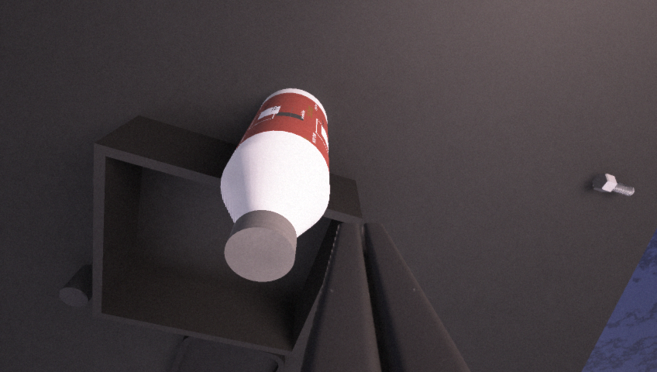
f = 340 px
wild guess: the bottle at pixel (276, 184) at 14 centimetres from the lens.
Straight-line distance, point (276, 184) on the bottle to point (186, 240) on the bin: 23.9 centimetres.
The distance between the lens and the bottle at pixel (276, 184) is 16.1 centimetres.
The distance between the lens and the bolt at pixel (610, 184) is 31.5 centimetres.
